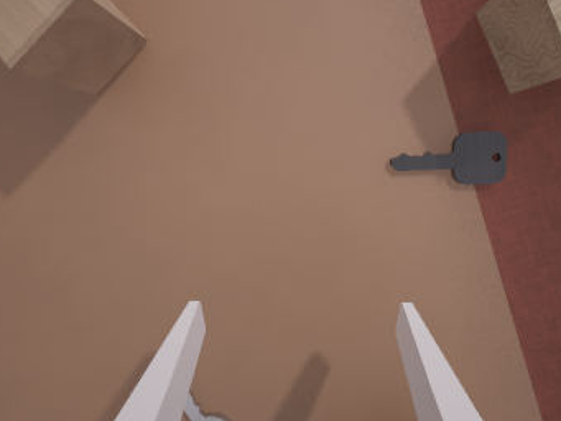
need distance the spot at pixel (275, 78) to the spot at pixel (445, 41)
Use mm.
roughly 75 mm
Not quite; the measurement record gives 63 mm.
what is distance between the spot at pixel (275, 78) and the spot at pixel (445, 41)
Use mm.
63 mm
